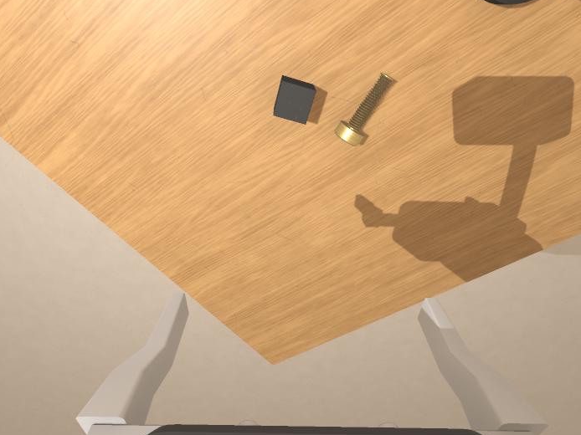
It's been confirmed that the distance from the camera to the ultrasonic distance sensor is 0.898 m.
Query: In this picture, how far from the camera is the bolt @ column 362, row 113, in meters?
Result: 0.327 m
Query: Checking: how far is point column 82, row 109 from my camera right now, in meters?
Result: 0.338 m
